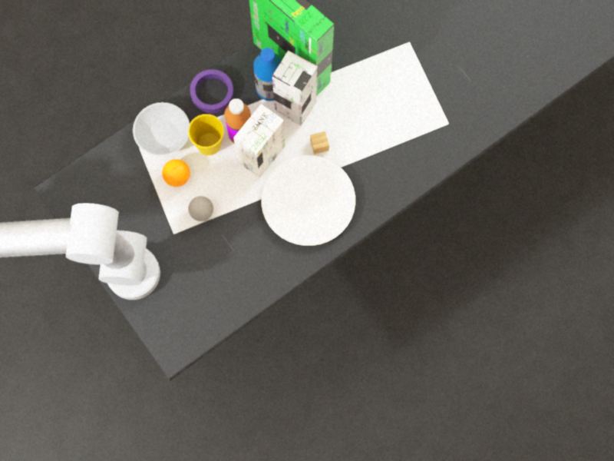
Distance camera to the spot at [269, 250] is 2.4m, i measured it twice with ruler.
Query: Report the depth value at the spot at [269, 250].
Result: 2.4m.
